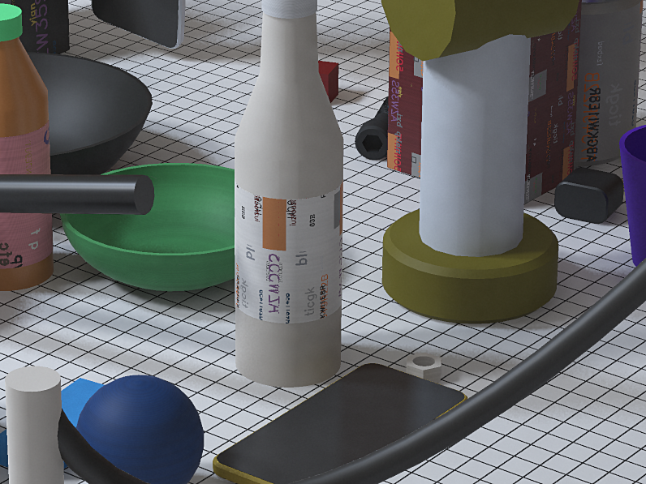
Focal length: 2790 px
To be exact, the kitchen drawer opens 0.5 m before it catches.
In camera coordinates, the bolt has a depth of 1.9 m.
